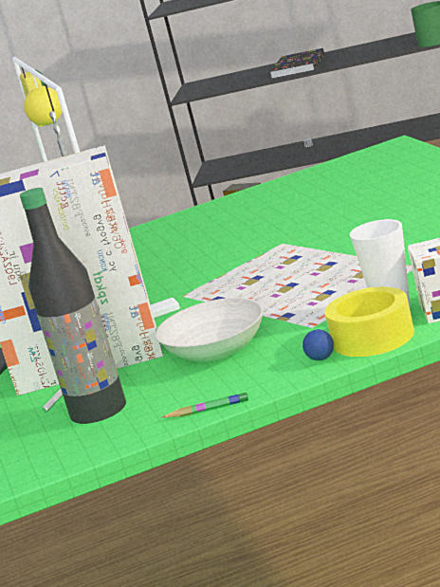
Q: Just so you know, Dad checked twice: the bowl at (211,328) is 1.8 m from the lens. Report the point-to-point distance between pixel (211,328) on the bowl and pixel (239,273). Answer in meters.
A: It comes to 0.23 m.
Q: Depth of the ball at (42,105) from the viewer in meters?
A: The camera is 2 m from the ball at (42,105).
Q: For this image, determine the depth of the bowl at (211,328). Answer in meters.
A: The answer is 1.8 m.
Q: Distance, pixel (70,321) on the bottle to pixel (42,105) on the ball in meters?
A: Straight line: 0.54 m.
